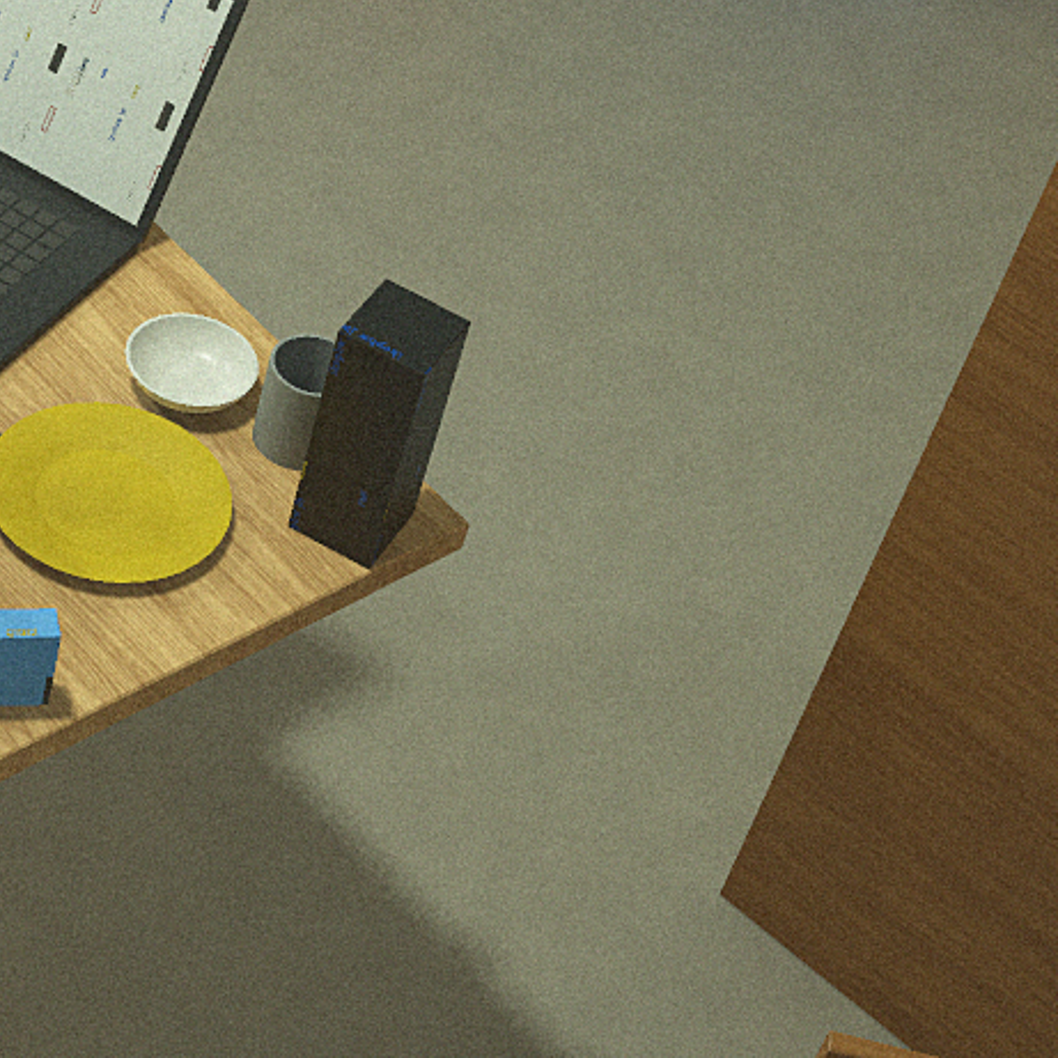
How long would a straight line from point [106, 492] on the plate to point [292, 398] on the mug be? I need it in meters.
Around 0.15 metres, point to point.
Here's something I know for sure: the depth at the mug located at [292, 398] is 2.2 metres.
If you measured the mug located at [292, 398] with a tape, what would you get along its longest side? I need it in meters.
0.1 metres end to end.
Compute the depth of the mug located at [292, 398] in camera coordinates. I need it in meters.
That's 2.2 metres.
